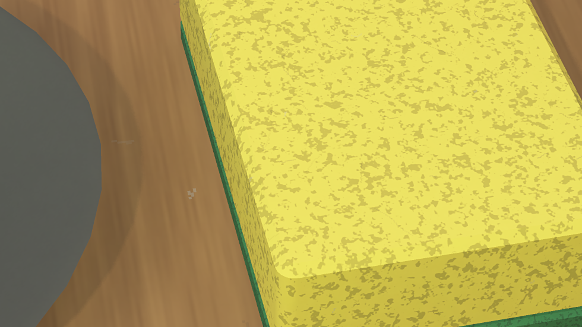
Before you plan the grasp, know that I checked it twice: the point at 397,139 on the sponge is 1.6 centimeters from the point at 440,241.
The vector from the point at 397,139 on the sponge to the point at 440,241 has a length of 1.6 centimeters.
